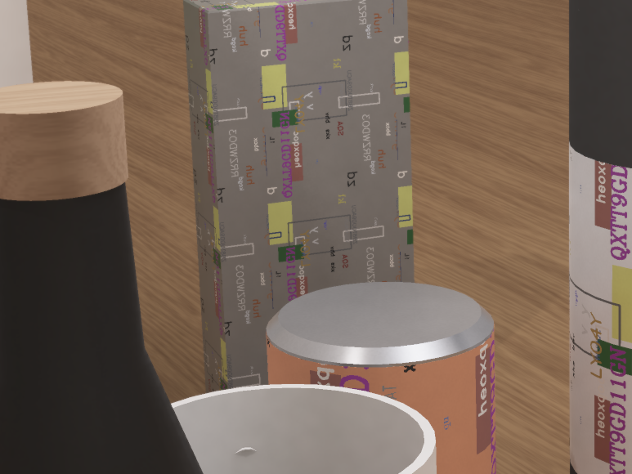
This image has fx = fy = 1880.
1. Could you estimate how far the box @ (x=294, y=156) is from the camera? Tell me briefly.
Approximately 771 mm.
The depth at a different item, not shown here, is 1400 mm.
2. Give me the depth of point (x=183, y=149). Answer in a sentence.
I'd estimate 1303 mm.
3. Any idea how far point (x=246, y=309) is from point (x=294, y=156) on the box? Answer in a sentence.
My estimate is 67 mm.
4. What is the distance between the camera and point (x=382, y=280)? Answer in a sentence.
That's 798 mm.
